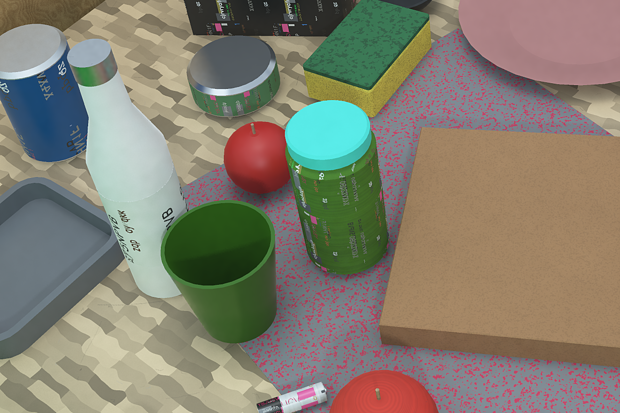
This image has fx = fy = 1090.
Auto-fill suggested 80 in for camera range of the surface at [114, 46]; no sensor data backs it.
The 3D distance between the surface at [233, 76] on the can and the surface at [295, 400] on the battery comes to 14 in.
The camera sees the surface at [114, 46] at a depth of 44 in.
